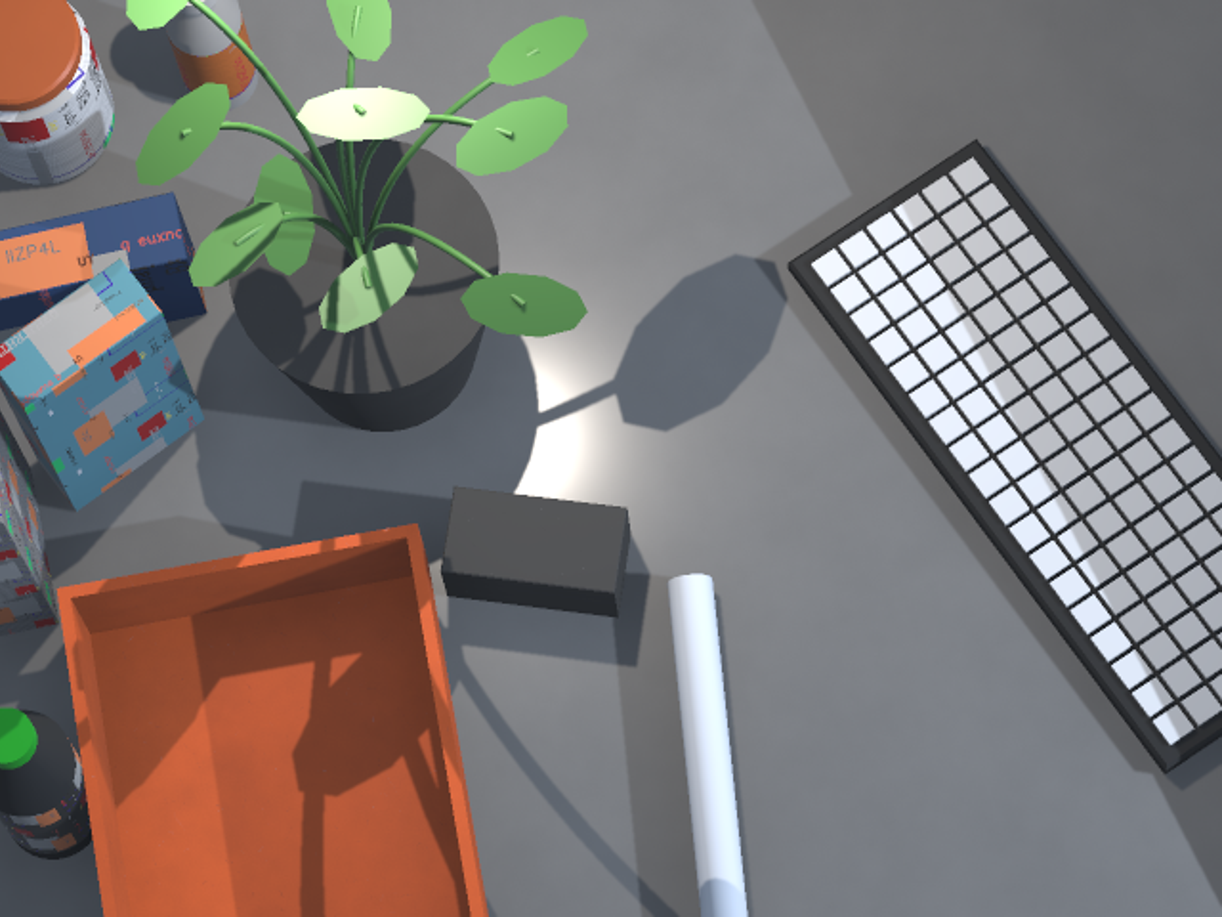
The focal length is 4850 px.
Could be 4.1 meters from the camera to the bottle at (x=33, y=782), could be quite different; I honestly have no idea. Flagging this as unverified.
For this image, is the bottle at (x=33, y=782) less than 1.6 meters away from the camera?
No
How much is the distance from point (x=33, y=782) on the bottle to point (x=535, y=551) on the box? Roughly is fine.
0.3 meters
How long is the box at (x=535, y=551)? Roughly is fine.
0.1 meters
